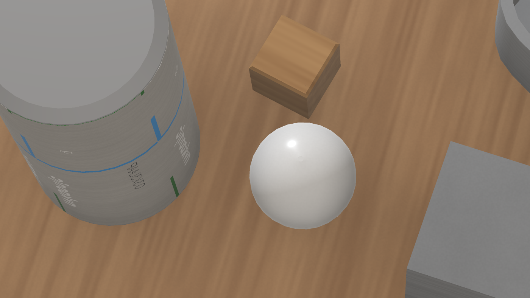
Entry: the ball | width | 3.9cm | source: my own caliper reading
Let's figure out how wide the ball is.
3.9cm.
